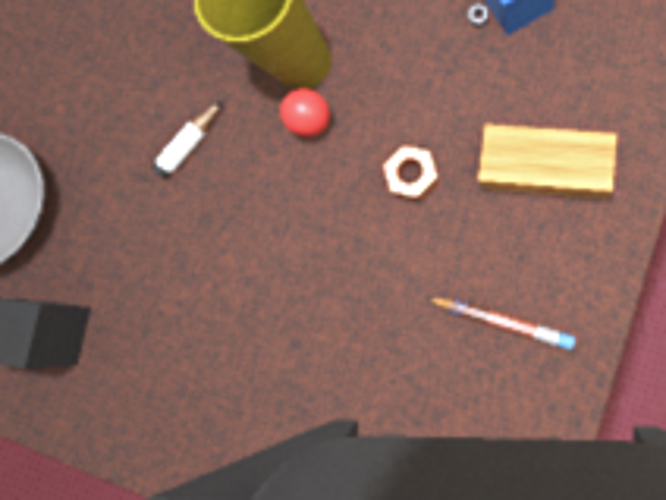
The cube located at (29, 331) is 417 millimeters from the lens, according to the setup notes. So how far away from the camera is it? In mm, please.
The camera sees the cube located at (29, 331) at a depth of 417 mm.
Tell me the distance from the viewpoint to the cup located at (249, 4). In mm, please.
The camera is separated from the cup located at (249, 4) by 390 mm.
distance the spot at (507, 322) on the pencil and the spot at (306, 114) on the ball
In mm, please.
Taking depth into account, the spot at (507, 322) on the pencil and the spot at (306, 114) on the ball are 190 mm apart.
